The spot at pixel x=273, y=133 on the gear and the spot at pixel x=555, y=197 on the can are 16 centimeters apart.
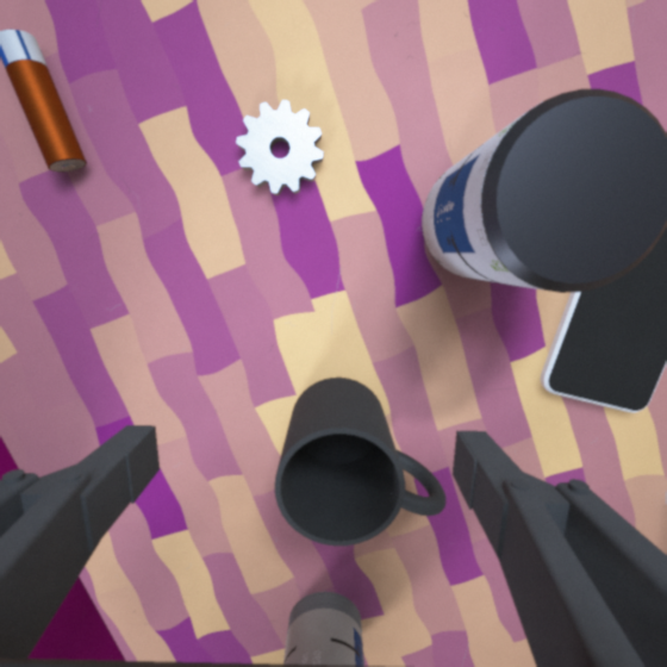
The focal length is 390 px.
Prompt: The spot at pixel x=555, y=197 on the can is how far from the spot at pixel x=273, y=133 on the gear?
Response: 16 centimeters

